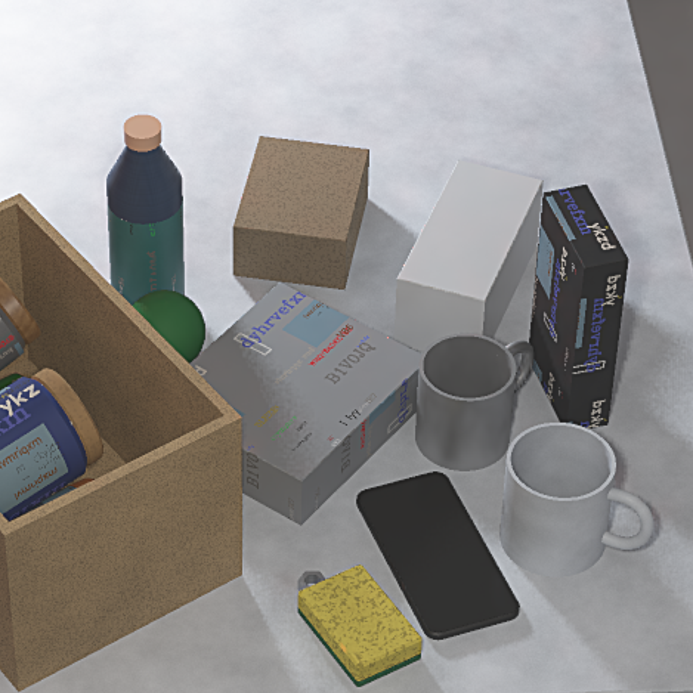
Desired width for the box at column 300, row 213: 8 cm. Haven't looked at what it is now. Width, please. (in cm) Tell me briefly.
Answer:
Around 10 cm across.
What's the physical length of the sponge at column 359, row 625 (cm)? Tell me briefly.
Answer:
Approximately 9 cm.
